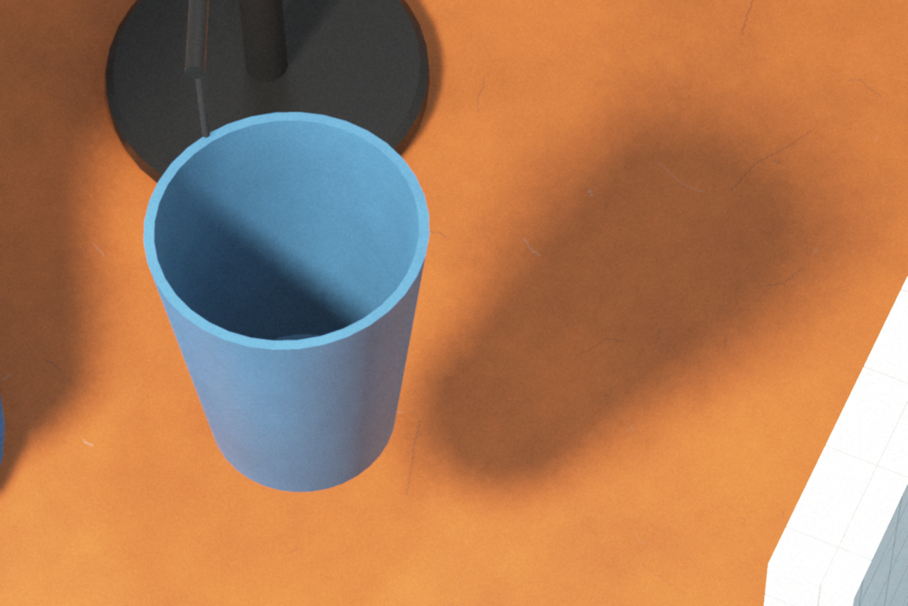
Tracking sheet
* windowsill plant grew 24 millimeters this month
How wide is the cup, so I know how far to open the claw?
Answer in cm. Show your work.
Distance ≈ 110.7 cm
Edges: (152, 275), (413, 323)
Size in the image = √((413 − 152)² + (323 − 275)²) = 265 px
Focal length ≈ 3880 px
Real size = distance × size in the image ÷ focal length = 110.7 × 265 ÷ 3880 = 7.6 cm
